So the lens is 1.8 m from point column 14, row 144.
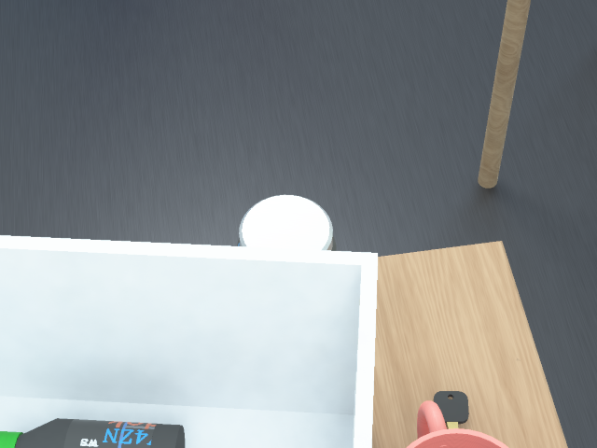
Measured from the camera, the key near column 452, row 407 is 0.79 m away.
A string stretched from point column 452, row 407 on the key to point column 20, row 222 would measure 1.05 m.
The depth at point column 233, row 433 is 0.78 m.
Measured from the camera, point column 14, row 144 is 1.8 m away.
